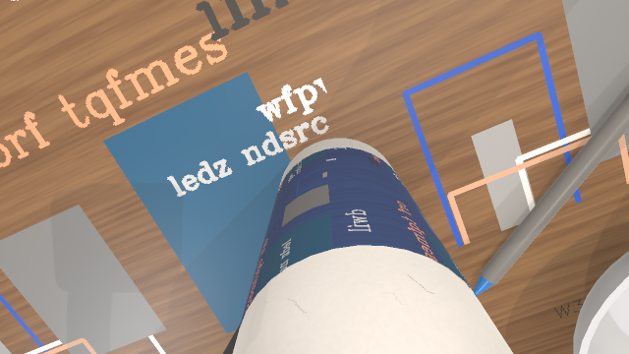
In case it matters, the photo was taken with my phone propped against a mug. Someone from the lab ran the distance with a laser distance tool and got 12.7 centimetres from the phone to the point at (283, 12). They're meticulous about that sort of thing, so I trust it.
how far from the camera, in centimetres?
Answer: 12.7 centimetres.
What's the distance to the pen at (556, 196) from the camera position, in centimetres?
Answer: About 14.1 centimetres.
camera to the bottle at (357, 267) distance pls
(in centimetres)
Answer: About 5.6 centimetres.
